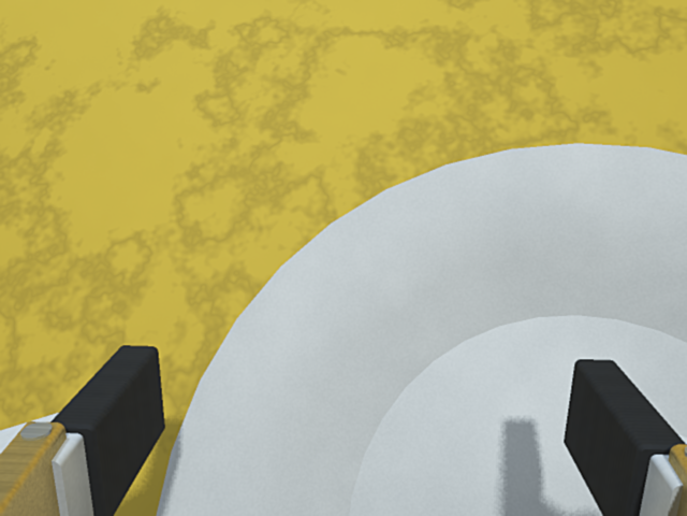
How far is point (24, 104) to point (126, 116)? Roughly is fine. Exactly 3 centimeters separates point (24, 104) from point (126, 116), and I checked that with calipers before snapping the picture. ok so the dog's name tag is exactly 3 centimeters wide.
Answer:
3 centimeters.
